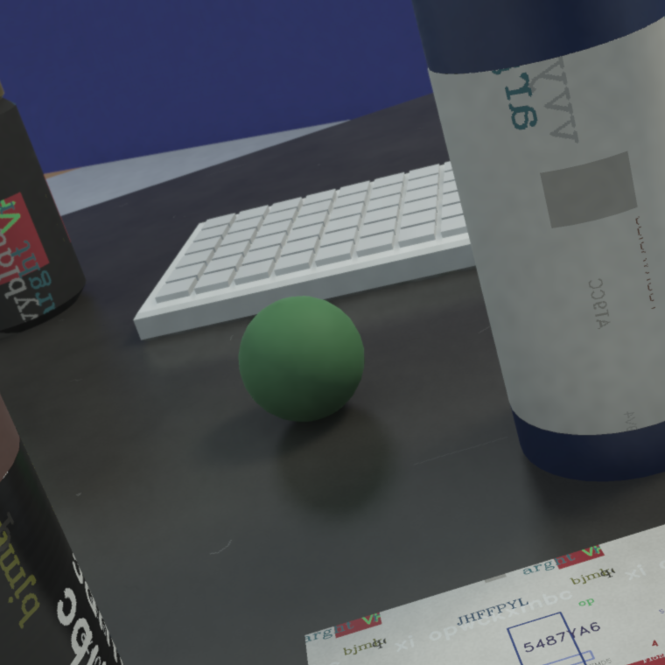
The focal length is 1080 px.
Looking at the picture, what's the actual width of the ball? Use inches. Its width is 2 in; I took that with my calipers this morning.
No need to estimate: it's 2 in.
